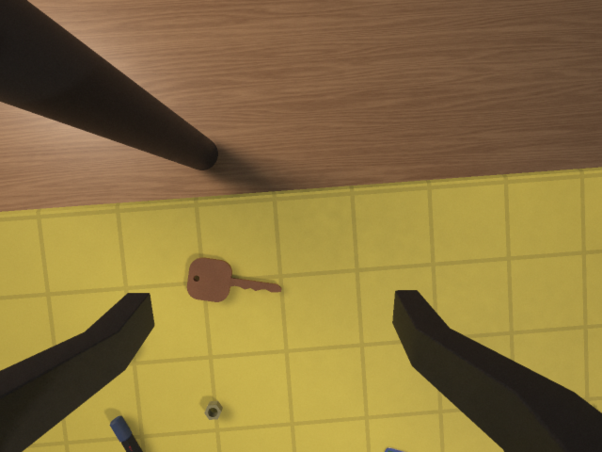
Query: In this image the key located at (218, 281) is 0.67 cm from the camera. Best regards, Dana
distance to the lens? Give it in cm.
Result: I think there's been a mix-up: it looks like 22.5 cm, not 0.67 cm.
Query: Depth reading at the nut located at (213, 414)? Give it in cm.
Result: 23.2 cm.
